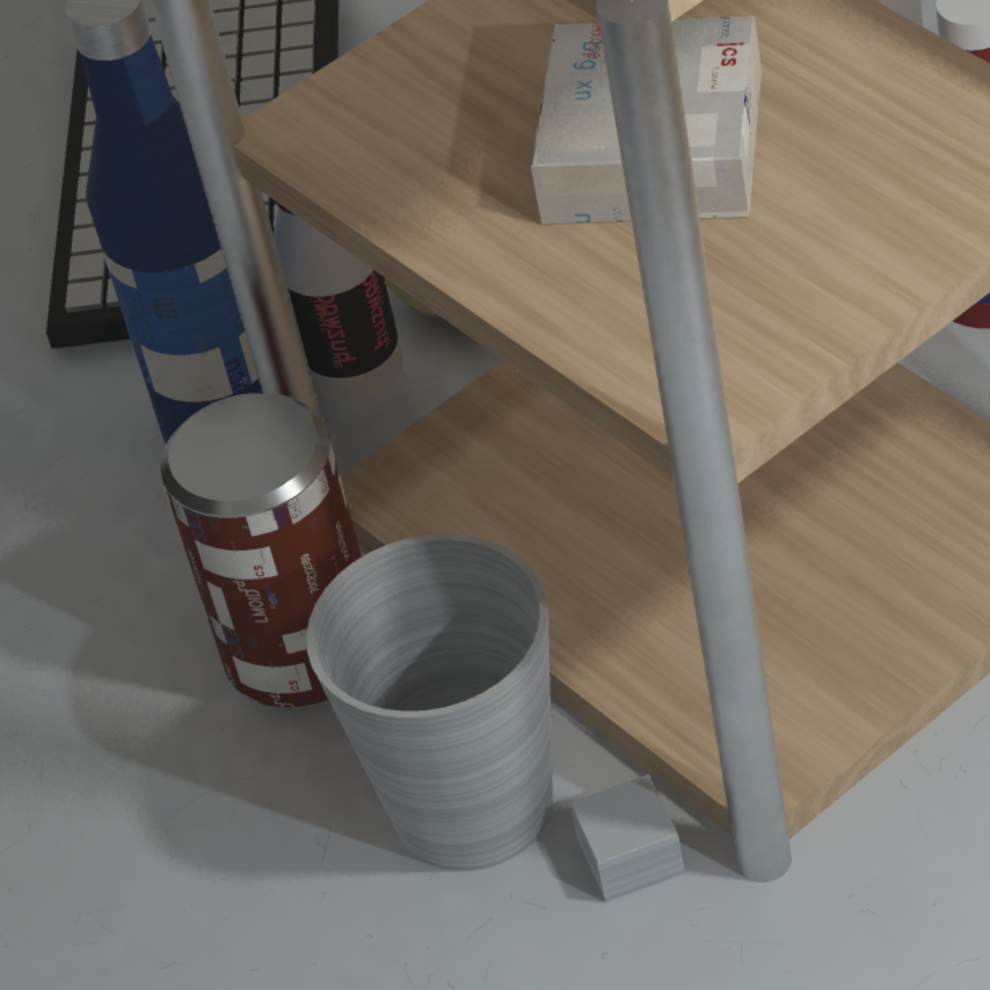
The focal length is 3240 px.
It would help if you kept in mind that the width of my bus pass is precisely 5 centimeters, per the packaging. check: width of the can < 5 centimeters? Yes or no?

no

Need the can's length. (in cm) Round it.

13

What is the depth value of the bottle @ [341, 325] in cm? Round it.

138

